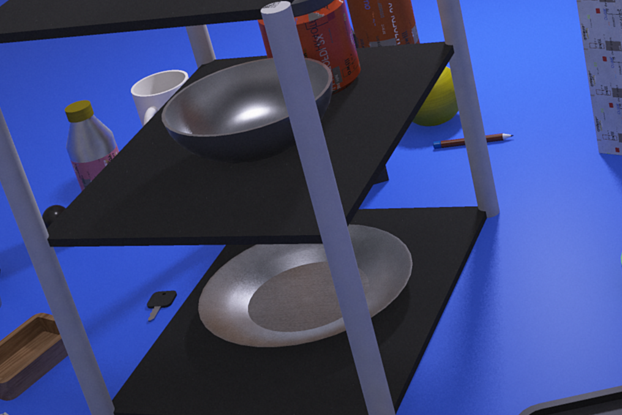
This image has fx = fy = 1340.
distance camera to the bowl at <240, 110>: 121cm
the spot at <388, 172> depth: 148cm
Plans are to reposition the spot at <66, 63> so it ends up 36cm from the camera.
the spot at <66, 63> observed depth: 206cm
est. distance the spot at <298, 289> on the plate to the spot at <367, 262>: 7cm
